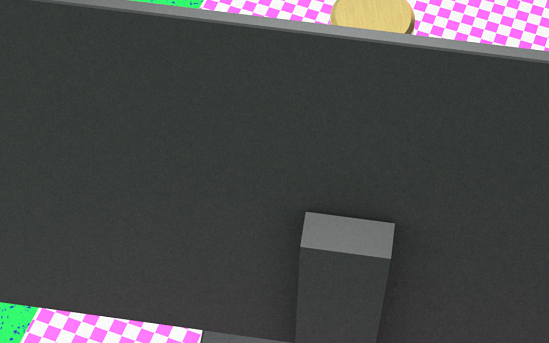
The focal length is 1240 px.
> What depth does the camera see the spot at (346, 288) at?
782mm
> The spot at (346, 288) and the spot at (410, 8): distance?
371mm
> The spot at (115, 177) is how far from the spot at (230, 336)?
287mm
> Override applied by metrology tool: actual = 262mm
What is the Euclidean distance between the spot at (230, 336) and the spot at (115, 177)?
262mm
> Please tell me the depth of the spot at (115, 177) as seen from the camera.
696mm
